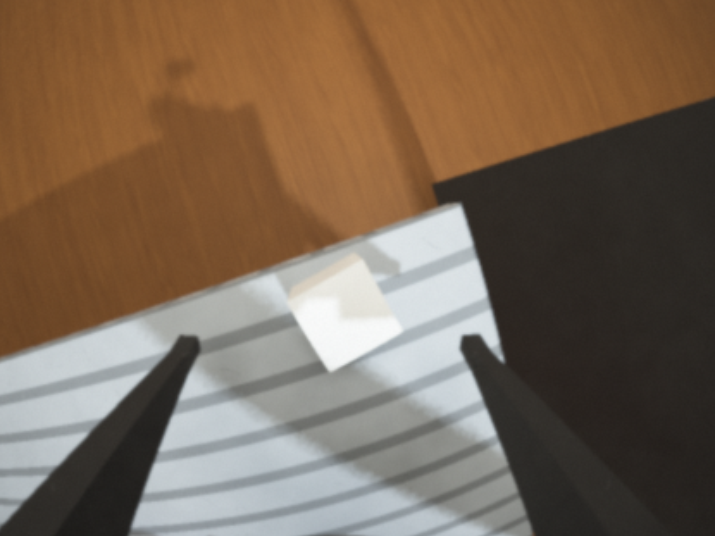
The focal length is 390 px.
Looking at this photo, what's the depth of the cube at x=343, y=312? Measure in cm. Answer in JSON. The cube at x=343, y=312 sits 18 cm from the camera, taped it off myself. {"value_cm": 18}
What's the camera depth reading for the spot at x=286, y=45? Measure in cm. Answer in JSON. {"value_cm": 102.4}
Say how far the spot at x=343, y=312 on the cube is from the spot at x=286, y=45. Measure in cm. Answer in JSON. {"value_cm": 110.4}
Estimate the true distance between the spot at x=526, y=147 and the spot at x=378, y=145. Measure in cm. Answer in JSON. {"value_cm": 49.1}
